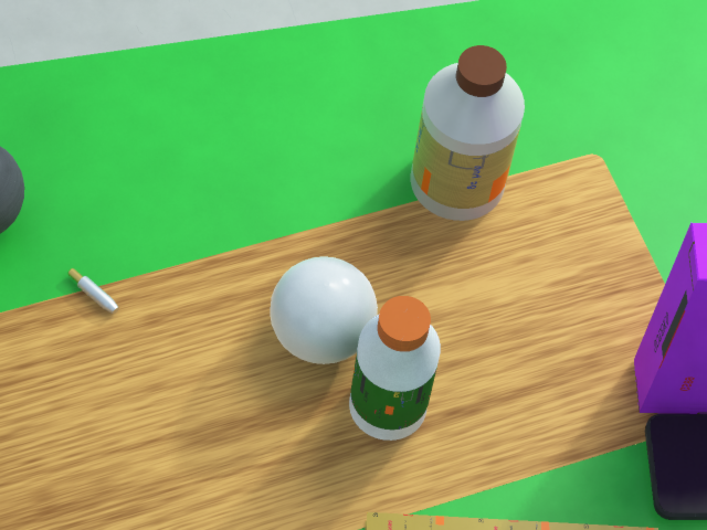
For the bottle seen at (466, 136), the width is 0.062 meters.
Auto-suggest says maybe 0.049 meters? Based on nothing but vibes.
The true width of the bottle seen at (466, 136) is 0.062 meters.
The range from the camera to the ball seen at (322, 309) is 1.199 meters.
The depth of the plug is 1.256 meters.
